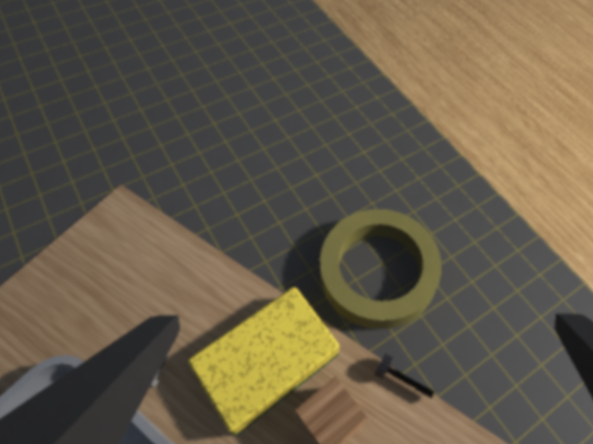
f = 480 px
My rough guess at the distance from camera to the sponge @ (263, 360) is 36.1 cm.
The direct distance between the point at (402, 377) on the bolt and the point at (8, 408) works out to 29.4 cm.
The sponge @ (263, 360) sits 38.4 cm from the camera.
